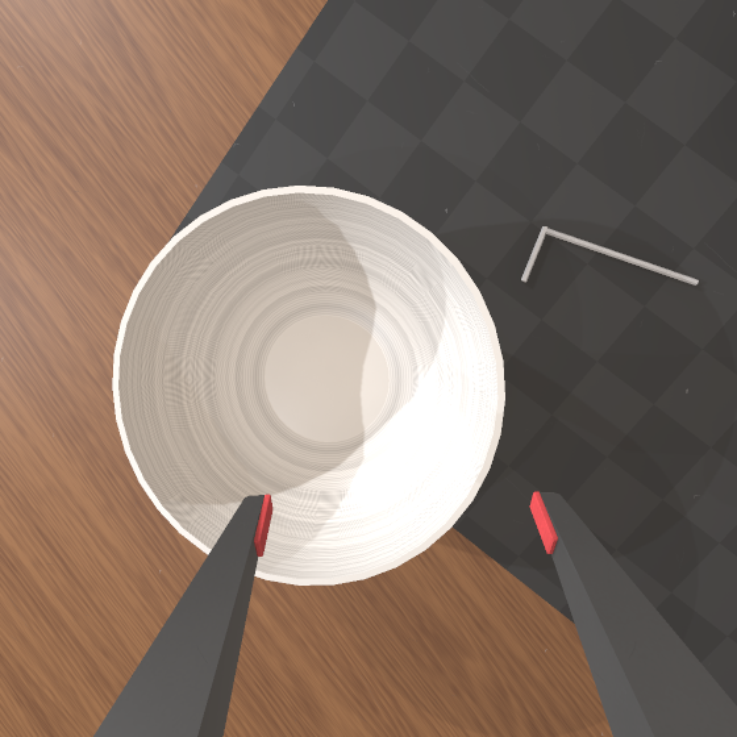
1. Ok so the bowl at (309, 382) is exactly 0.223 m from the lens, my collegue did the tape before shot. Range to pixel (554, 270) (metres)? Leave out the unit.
0.208
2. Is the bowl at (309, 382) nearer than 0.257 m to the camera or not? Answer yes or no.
yes
